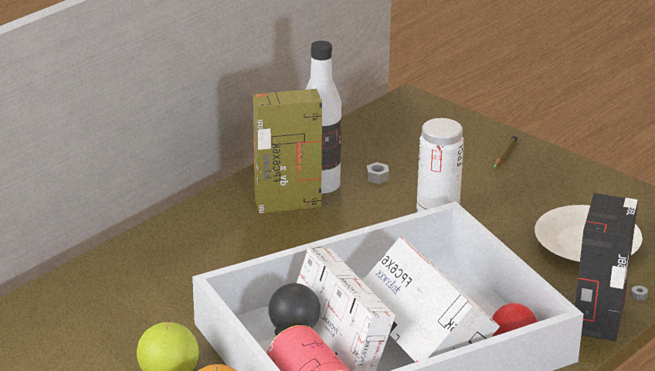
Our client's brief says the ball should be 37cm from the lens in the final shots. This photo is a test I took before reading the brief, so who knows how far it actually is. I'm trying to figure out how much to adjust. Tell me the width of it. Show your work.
Distance from the camera ≈ 198.4 cm
Endpoints: (268, 309), (319, 303)
Apparent size = √((319 - 268)² + (309 - 303)²) = 51 px
Focal length ≈ 1580 px
Real size = distance from the camera × apparent size / focal length = 198.4 × 51 / 1580 = 6.4 cm
